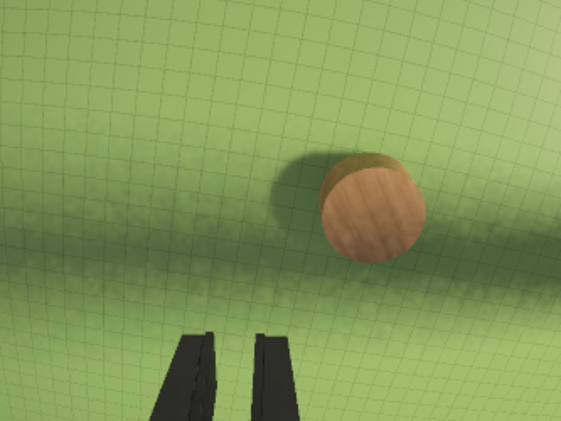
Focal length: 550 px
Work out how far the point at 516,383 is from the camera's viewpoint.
~30.9 centimeters

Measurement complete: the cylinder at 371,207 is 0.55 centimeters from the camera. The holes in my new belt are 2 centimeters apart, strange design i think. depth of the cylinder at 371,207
0.55 centimeters can't be right. It looks like about 23.9 centimeters.

